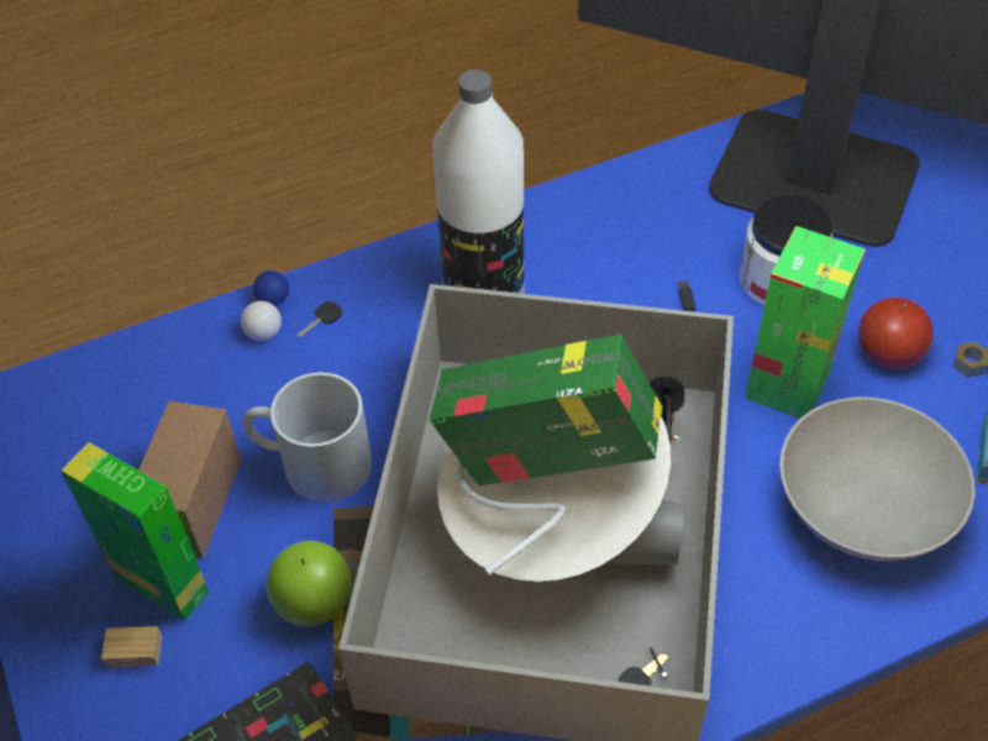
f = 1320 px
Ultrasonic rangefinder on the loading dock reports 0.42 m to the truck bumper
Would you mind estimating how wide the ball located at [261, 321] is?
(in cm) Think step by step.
Distance: about 140.6 cm
Edge pixels: (241, 321), (280, 321)
Size in pixels = 280 - 241 = 39 px
Real size = distance * size in pixels / focal length = 140.6 * 39 / 1320 = 4.2 cm
